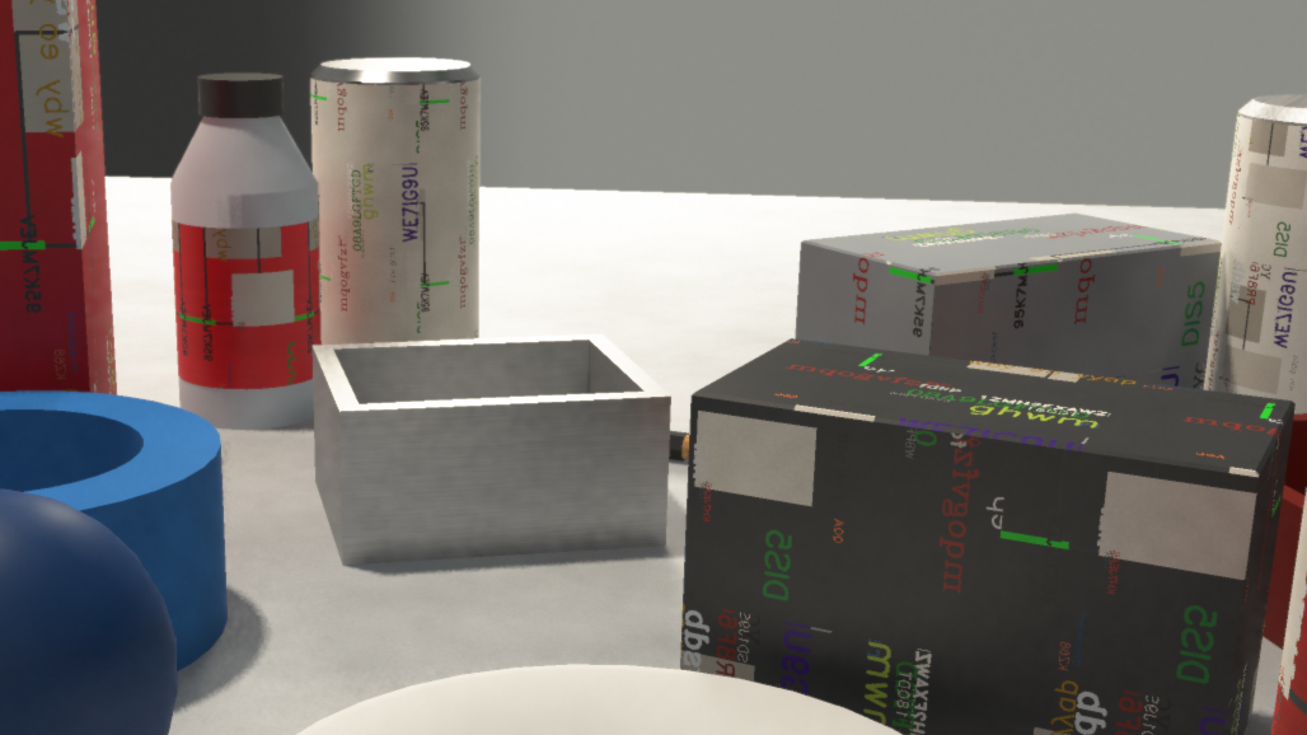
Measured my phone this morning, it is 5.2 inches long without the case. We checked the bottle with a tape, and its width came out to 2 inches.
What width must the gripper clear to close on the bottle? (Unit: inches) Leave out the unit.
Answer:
2
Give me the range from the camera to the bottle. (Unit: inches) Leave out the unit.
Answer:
24.3
